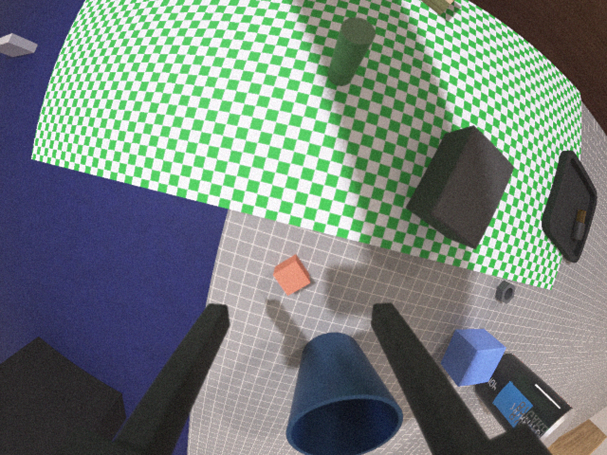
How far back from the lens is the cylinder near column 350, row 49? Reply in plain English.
Around 11.1 cm.
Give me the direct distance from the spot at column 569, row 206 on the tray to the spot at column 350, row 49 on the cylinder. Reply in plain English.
roughly 29.5 cm
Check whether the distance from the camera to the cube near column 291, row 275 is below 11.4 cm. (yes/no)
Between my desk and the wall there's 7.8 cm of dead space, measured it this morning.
no
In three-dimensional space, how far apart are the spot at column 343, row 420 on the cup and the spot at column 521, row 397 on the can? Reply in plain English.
It comes to 18.1 cm.
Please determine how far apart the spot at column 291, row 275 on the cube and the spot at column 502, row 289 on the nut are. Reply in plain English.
Roughly 19.8 cm.
